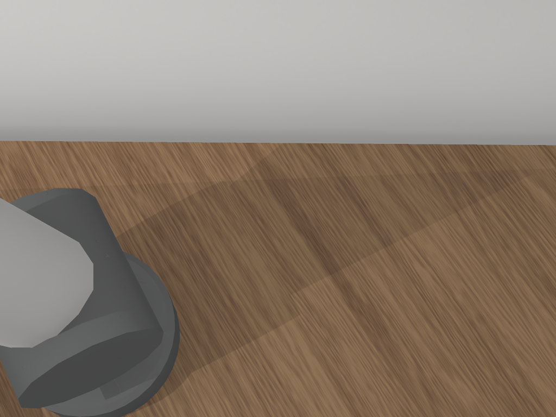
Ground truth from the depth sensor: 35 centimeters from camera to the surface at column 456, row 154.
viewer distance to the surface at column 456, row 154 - 35 centimeters
